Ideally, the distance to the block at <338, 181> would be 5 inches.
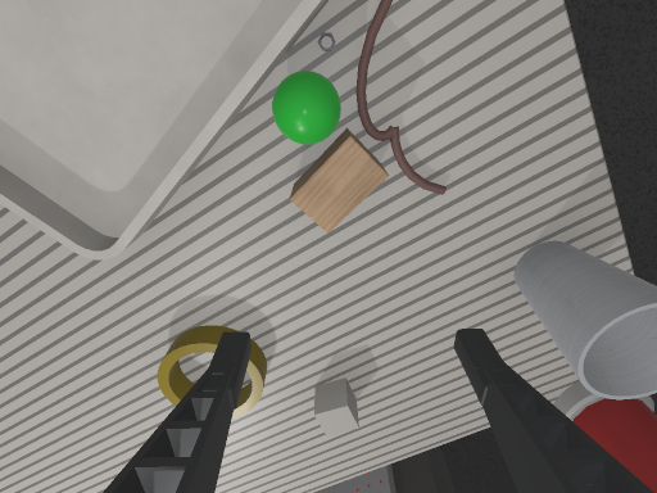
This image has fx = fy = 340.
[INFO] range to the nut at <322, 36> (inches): 8
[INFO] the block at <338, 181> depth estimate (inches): 9
